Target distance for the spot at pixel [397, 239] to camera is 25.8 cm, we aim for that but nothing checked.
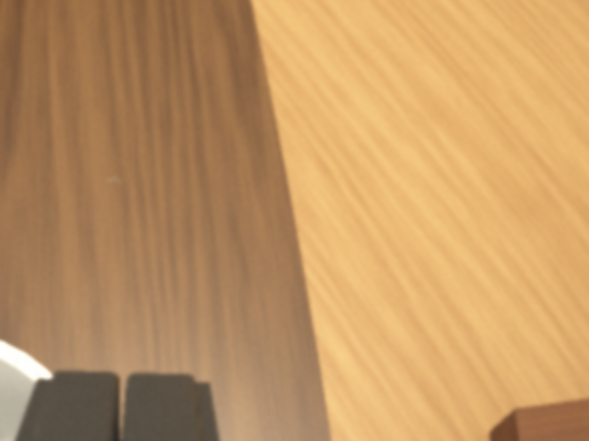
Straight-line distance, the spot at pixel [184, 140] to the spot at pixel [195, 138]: 0.4 cm.
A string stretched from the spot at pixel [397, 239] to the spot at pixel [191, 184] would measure 7.3 cm.
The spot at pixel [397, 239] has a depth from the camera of 26.9 cm.
